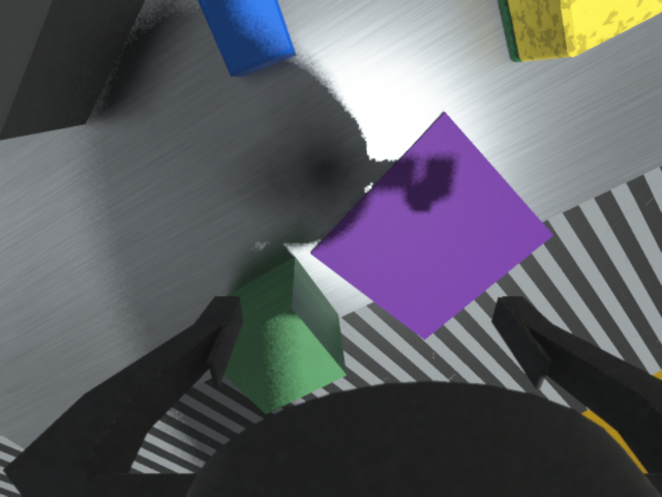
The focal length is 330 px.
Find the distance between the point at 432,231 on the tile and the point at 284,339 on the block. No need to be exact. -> around 10 centimeters
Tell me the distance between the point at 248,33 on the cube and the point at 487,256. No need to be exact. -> around 17 centimeters
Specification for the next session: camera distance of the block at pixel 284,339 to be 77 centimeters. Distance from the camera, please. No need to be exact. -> around 16 centimeters
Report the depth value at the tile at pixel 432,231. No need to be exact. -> around 19 centimeters
